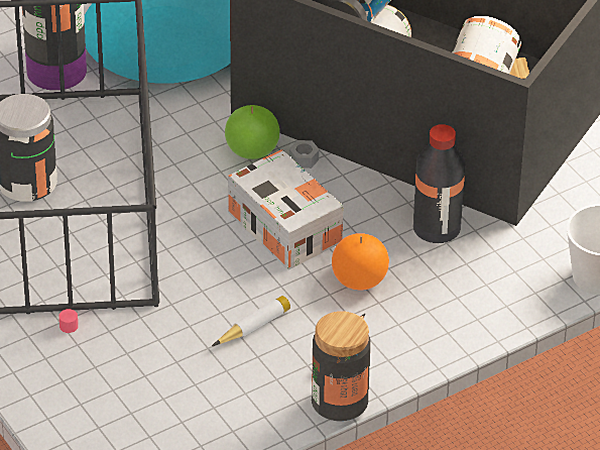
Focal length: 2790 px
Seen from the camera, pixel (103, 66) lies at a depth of 3.53 metres.
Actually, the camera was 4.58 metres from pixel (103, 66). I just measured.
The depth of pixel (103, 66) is 4.58 metres.
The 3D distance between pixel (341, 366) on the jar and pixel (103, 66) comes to 0.86 metres.
